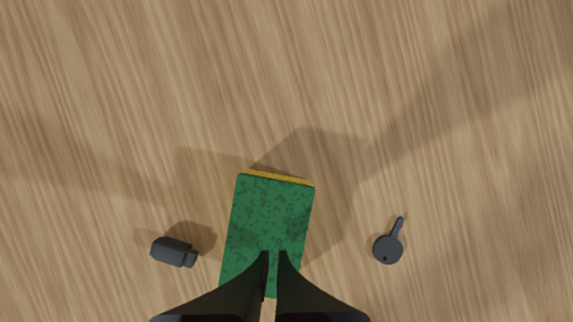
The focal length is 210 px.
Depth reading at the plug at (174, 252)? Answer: Approx. 17.8 cm
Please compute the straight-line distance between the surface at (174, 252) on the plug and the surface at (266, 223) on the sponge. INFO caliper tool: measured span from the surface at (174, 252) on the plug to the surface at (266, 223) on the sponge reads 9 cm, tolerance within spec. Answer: 9 cm
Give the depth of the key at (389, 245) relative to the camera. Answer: Approx. 18.6 cm
